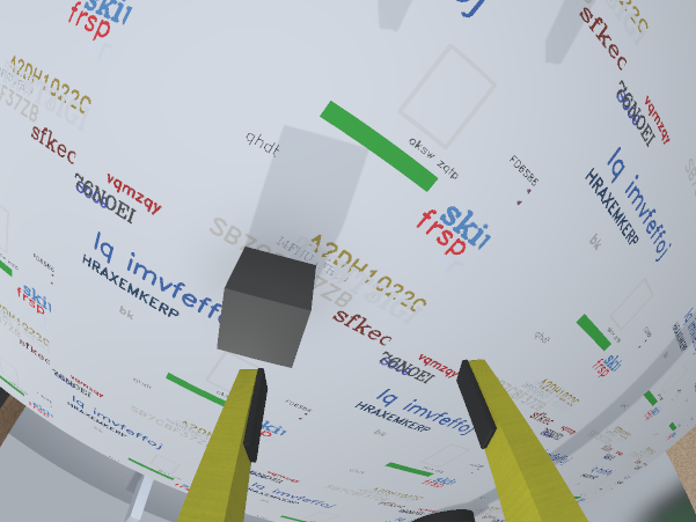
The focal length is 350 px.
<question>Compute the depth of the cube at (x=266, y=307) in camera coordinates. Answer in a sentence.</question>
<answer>The camera is 5.3 in from the cube at (x=266, y=307).</answer>
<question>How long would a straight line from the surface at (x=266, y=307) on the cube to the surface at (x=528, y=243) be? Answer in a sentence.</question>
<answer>I get 5.1 in.</answer>
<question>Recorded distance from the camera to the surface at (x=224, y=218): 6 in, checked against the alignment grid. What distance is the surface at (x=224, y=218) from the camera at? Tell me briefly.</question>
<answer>6 in from the camera.</answer>
